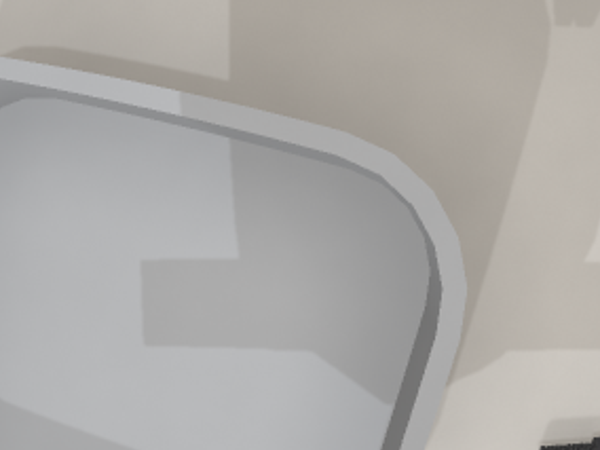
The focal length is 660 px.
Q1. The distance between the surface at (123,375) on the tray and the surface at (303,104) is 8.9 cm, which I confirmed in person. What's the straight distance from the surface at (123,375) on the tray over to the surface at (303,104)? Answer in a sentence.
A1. Measured in 3D, the distance from the surface at (123,375) on the tray to the surface at (303,104) is 8.9 cm.

